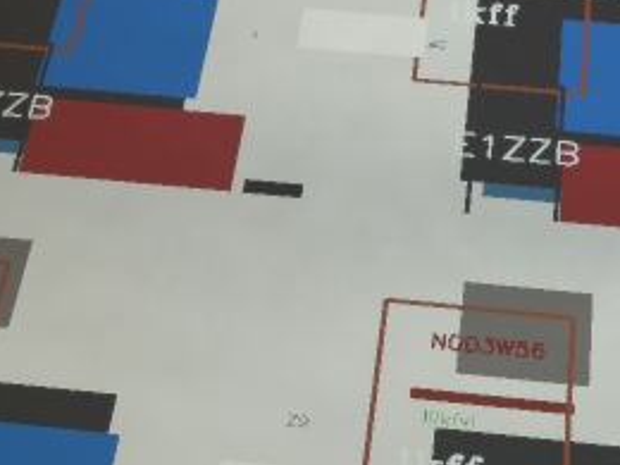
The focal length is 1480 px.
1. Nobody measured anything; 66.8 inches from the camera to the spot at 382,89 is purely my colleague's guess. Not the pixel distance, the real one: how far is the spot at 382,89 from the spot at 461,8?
The segment joining the spot at 382,89 and the spot at 461,8 has a length of 2.5 inches.
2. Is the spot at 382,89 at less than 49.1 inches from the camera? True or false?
true
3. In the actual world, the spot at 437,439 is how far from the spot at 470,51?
As the crow flies, the spot at 437,439 to the spot at 470,51 is 8 inches.
